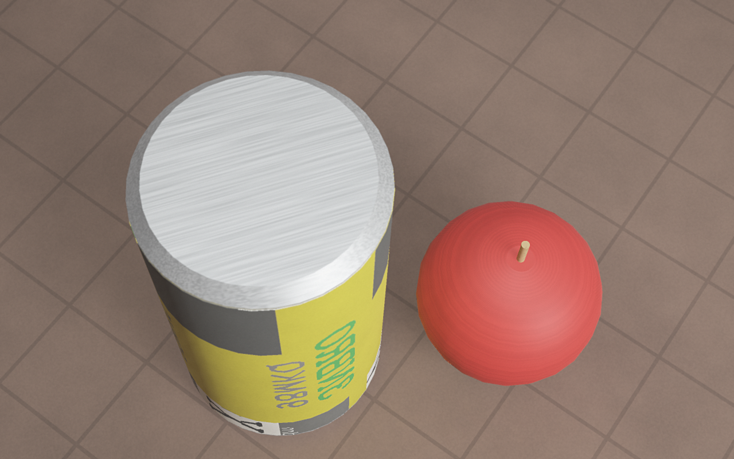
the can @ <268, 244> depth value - 26 cm
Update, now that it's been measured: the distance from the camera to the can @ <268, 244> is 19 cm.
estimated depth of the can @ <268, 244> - 19 cm
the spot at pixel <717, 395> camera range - 27 cm
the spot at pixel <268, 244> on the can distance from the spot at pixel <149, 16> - 15 cm
